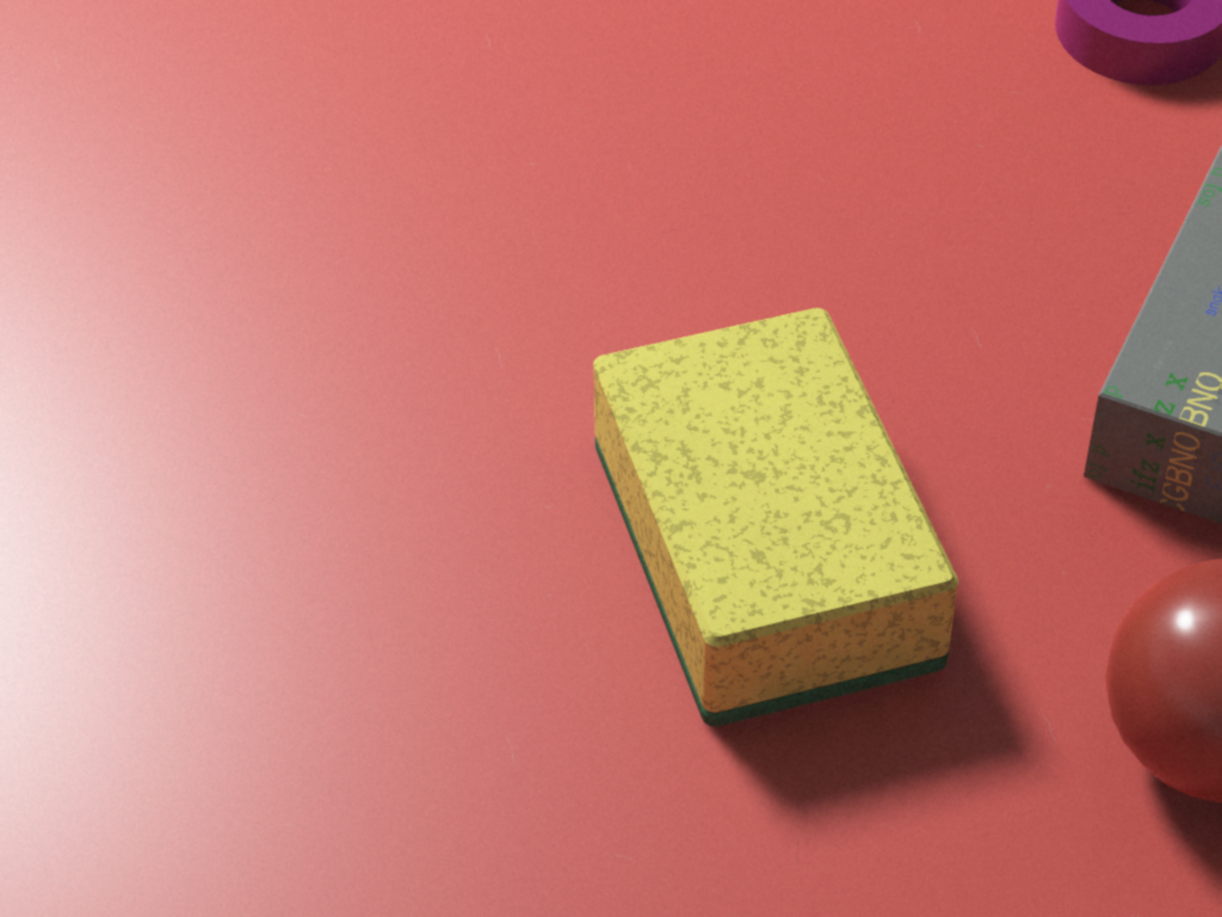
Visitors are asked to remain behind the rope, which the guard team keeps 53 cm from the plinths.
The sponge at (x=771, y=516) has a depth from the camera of 79 cm.
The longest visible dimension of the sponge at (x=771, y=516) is 12 cm.
